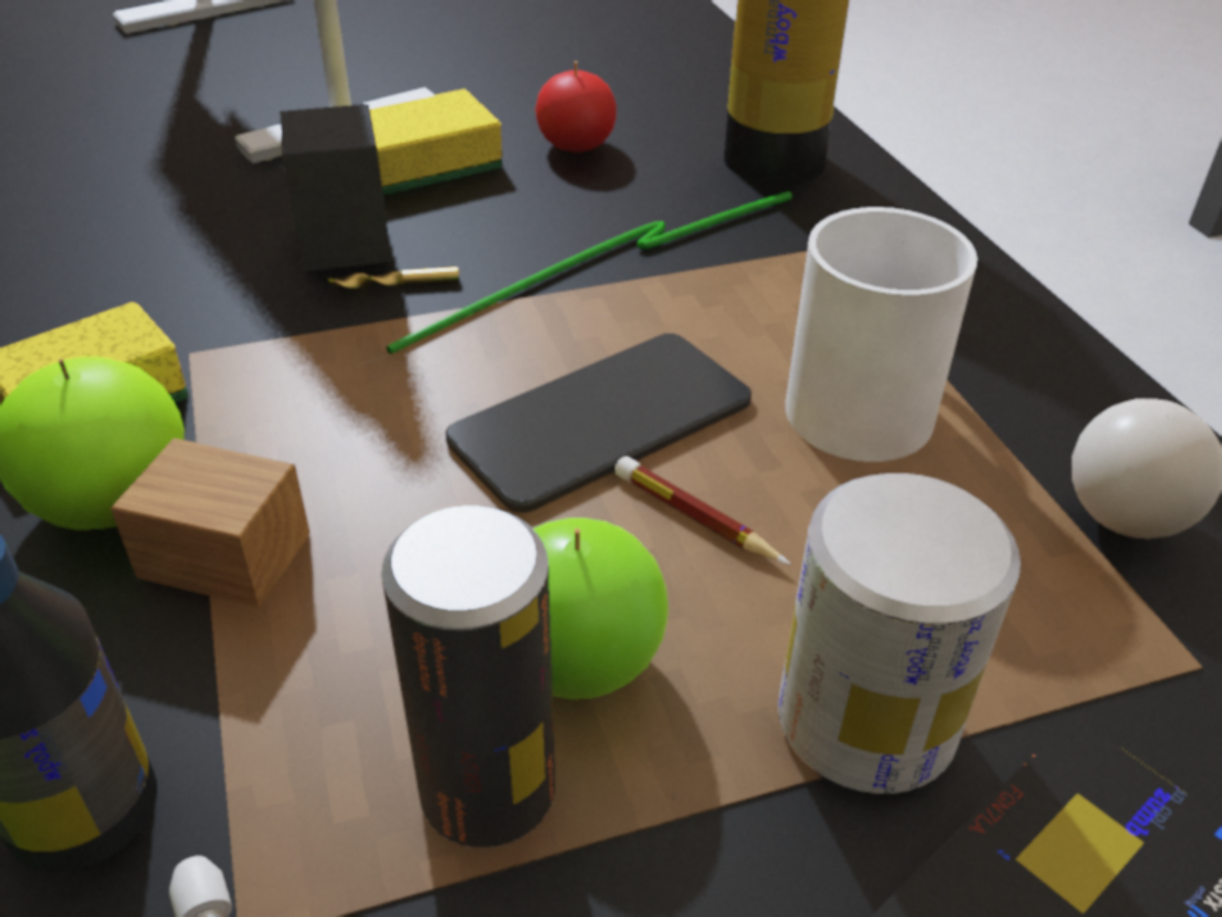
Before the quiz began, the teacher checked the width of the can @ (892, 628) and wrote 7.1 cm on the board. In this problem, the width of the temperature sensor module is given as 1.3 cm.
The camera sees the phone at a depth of 61.7 cm.
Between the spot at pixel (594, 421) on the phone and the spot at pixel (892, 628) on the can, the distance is 26.1 cm.
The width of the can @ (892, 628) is 7.1 cm.
